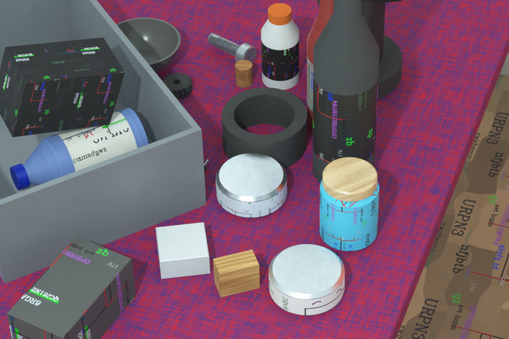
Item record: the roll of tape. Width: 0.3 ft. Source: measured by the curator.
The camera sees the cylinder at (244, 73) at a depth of 5.7 ft.
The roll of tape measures 0.3 ft across.
